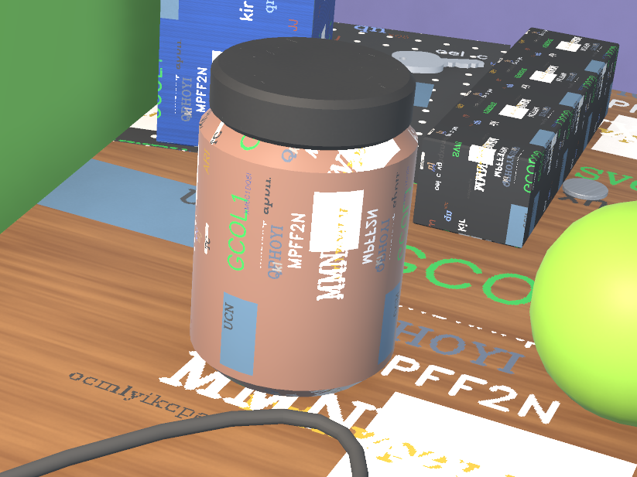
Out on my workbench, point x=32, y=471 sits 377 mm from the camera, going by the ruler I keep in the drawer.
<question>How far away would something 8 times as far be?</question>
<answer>3016 mm</answer>
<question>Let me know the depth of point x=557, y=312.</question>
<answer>around 406 mm</answer>
